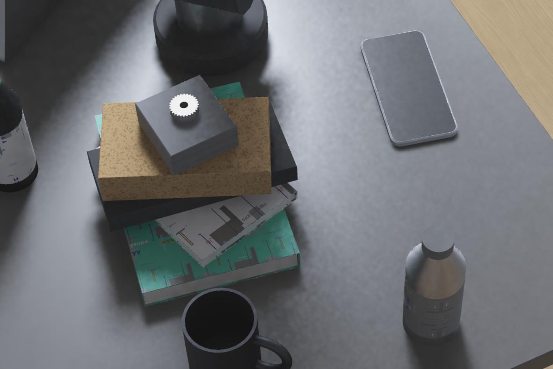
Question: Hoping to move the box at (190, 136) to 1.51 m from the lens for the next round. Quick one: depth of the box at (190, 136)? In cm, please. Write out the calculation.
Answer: Actual size ≈ 7.9 cm
Edges: (150, 141), (223, 107)
Apparent size = √((223 - 150)² + (141 - 107)²) = 81 px
Focal length ≈ 1470 px
Distance = focal length × actual size / apparent size = 1470 × 7.9 / 81 = 143.4 cm
